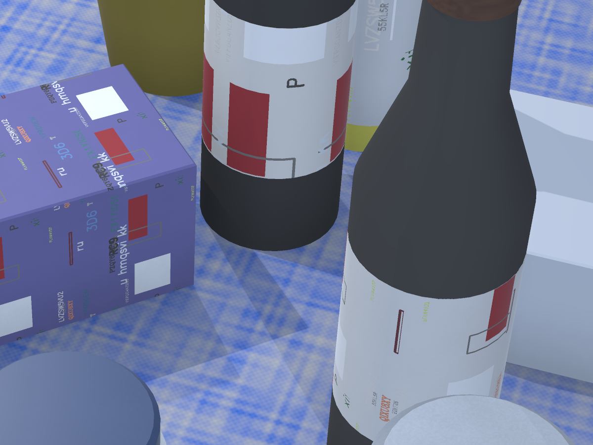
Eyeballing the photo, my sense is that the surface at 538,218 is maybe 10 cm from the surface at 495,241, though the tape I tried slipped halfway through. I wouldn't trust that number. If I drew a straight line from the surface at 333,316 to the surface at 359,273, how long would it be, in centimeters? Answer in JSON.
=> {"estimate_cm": 14.3}
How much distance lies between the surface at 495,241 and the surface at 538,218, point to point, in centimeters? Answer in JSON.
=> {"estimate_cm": 13}
